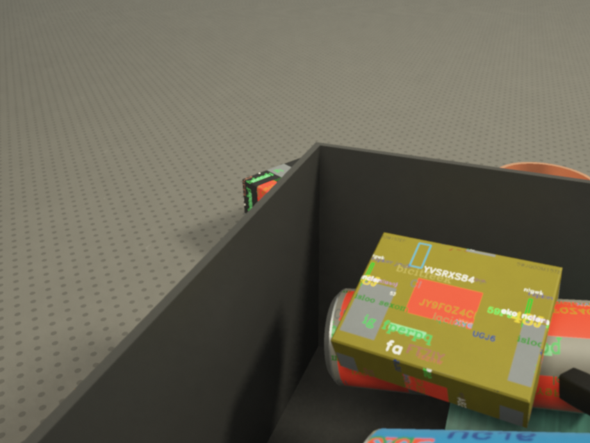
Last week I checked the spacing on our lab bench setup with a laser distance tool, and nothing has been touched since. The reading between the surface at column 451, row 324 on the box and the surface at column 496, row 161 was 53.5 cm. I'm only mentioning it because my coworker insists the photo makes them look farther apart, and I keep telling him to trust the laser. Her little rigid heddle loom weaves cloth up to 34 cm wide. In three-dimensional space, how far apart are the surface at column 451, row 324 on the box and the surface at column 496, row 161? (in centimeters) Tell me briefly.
53.5 cm
